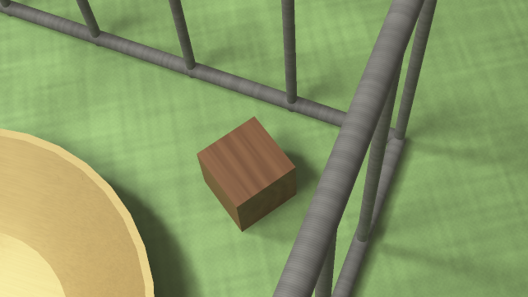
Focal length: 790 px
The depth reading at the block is 29 centimetres.
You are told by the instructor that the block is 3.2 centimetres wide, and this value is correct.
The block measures 3.2 centimetres across.
